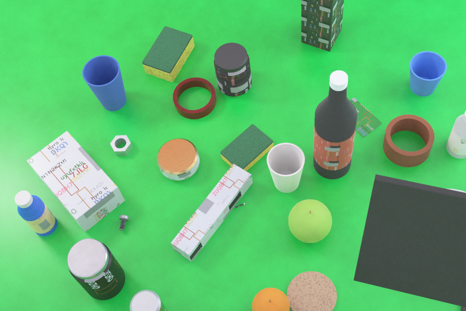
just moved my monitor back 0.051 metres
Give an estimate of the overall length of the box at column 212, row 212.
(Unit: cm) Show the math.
Distance from the camera ≈ 133.0 cm
Opposite edges: (180, 254), (244, 170)
Span in pixels = √((244 - 180)² + (254 - 170)²) = 106 px
Focal length ≈ 680 px
Physical span = distance from the camera × span in pixels / focal length = 133.0 × 106 / 680 = 20.7 cm
